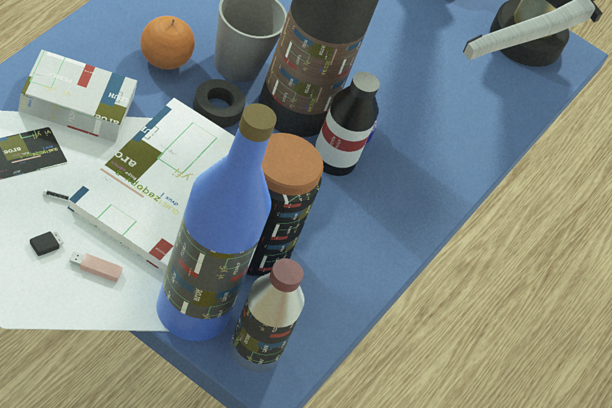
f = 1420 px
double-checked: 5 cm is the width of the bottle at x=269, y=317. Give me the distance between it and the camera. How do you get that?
Physical size ~ 5.0 cm (given)
Endpoints: (245, 304), (294, 325)
Apparent size = sqrt((294 - 245)**2 + (325 - 304)**2) = 53 px
Distance from the camera = focal length * physical size / apparent size = 1420 * 5.0 / 53 = 134.0 cm
